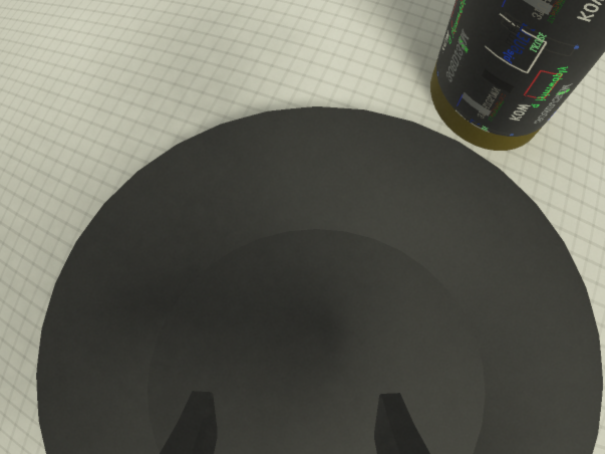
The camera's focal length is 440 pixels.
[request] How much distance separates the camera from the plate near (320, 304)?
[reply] approximately 16.7 cm
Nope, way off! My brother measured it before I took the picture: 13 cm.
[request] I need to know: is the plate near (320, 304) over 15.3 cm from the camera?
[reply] nope
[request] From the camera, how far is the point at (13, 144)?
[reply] approximately 15.9 cm
